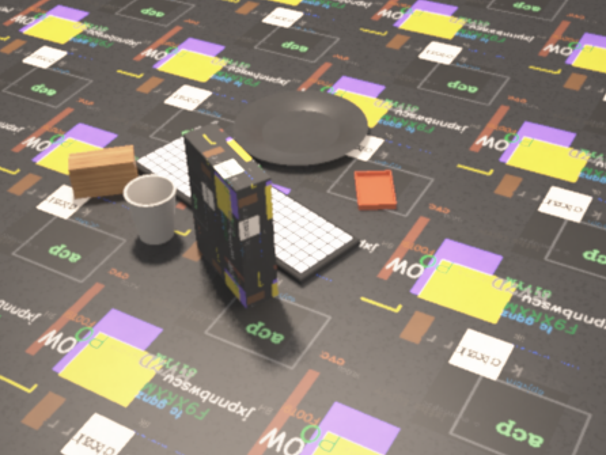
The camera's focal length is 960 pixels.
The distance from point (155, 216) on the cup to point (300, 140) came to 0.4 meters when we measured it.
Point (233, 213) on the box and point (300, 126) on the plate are 0.5 meters apart.
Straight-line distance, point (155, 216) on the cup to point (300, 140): 0.4 meters.
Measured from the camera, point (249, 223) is 1.4 meters away.
